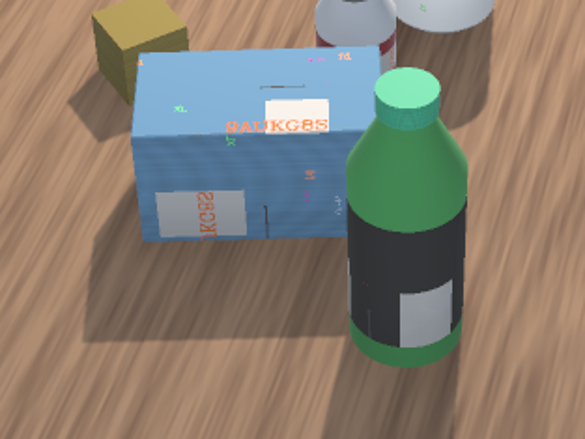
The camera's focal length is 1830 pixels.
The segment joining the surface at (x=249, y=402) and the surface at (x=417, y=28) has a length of 0.315 meters.
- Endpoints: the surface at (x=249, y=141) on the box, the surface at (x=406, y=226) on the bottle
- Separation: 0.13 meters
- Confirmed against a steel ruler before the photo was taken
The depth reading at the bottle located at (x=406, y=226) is 0.891 meters.
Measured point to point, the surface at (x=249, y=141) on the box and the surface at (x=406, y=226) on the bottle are 0.13 meters apart.
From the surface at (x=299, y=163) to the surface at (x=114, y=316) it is 0.131 meters.
